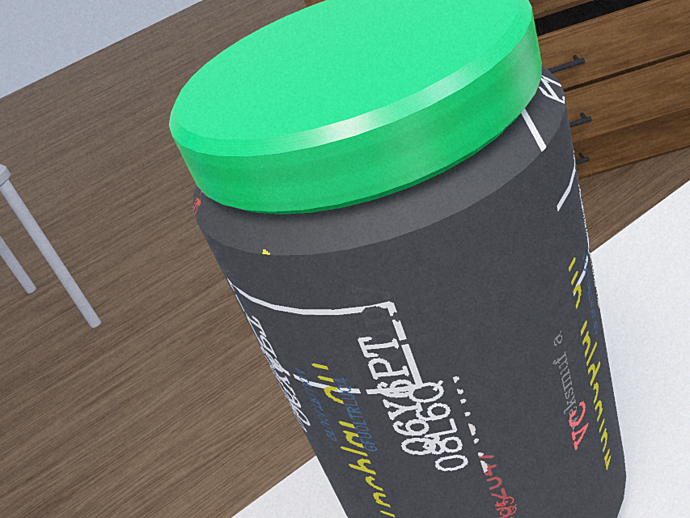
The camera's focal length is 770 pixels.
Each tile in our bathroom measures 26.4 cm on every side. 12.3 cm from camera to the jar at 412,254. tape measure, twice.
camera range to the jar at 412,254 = 12.3 cm.
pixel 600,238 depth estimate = 154.5 cm.
